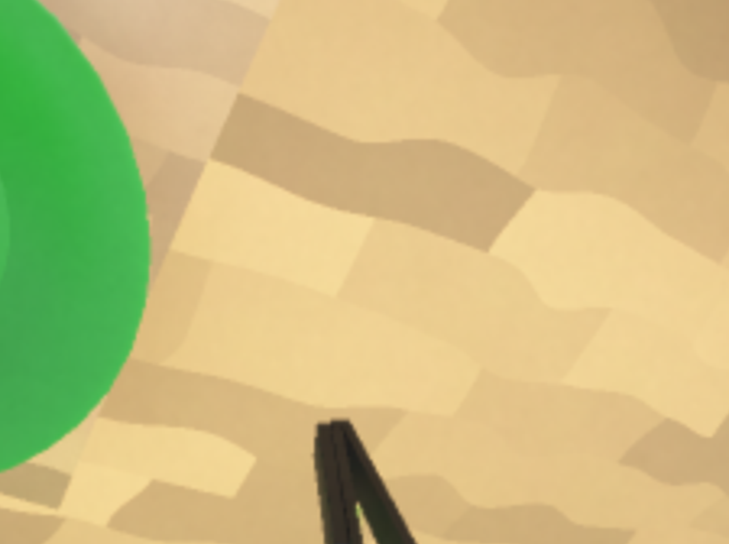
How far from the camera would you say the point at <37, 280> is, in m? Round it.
It's 0.17 meters away.
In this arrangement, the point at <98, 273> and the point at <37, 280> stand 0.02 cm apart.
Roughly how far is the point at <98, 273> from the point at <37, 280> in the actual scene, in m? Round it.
It looks closer to 0.02 meters, so I'd double-check that 0.02 cm.
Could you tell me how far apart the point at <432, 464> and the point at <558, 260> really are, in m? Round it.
It comes to 0.08 meters.
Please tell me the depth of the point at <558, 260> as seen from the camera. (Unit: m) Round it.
Approximately 0.21 meters.
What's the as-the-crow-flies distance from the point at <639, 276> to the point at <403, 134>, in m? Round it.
roughly 0.09 meters
